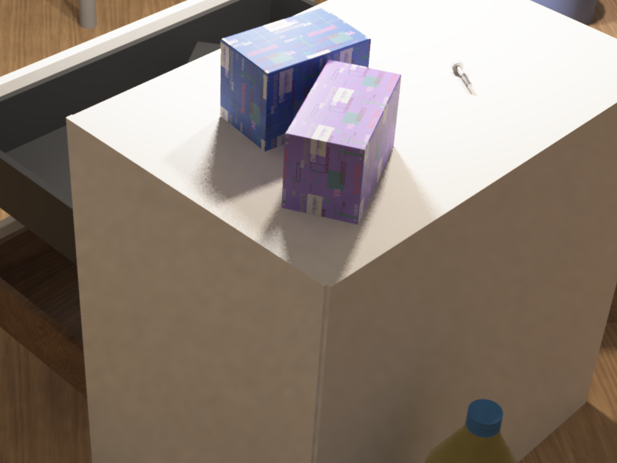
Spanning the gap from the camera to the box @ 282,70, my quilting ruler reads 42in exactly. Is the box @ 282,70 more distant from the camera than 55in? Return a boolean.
False

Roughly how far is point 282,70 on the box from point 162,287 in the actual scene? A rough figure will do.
About 9in

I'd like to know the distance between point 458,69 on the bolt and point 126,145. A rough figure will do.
About 13in

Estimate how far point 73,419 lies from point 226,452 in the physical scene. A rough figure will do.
About 14in

